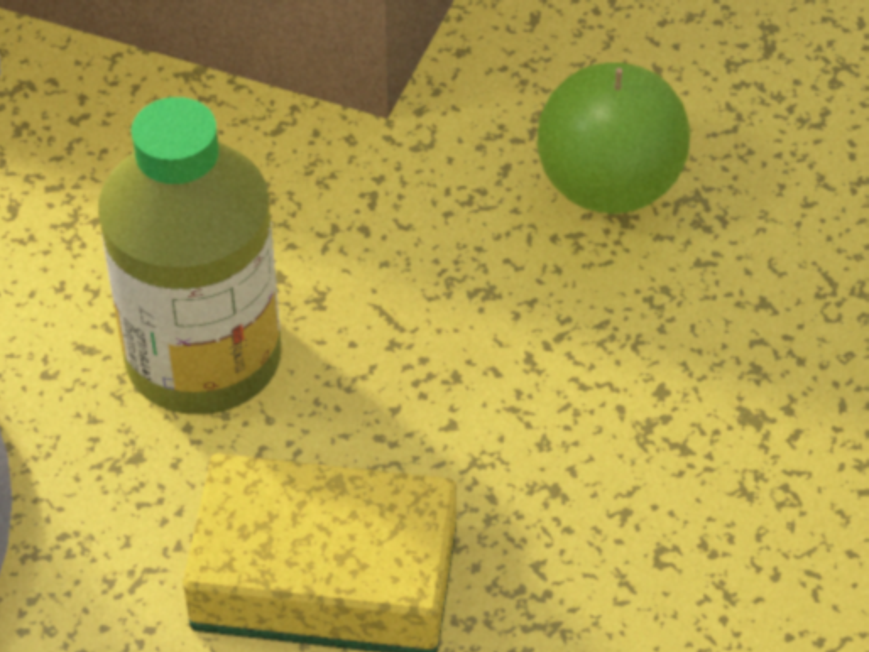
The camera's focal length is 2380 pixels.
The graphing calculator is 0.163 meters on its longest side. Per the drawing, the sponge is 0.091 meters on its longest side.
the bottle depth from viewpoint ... 0.846 meters
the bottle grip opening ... 0.061 meters
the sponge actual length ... 0.091 meters
